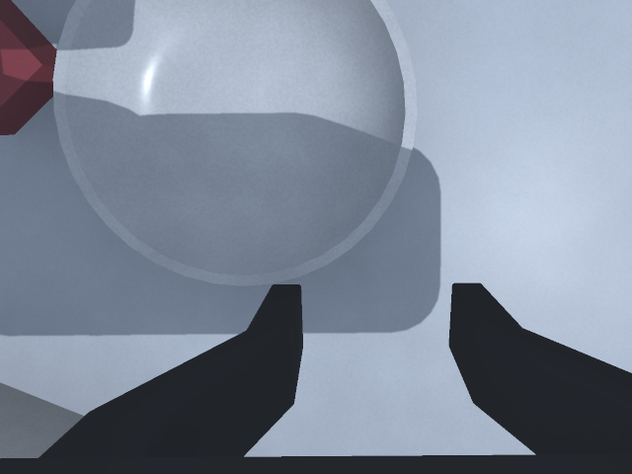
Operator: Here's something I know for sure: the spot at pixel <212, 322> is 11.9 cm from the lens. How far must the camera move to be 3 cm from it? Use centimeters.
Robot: 8.9 cm
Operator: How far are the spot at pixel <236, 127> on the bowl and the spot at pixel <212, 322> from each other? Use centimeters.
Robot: 4.6 cm
